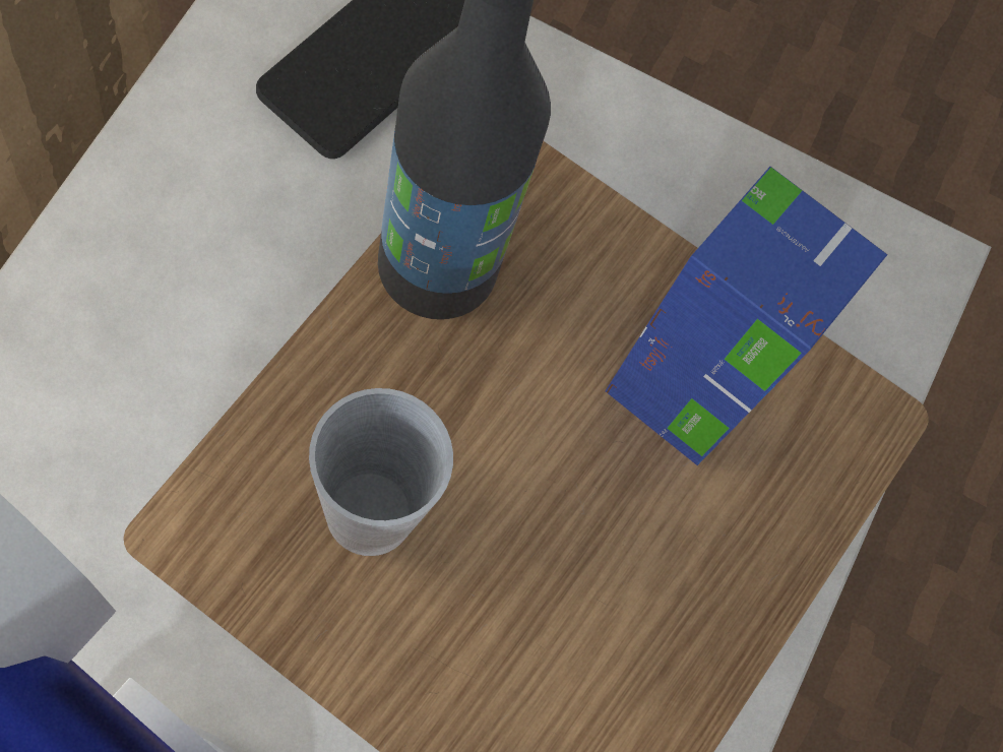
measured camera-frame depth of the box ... 656 millimeters
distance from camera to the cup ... 788 millimeters
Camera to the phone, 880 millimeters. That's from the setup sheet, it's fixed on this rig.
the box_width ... 71 millimeters
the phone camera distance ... 880 millimeters
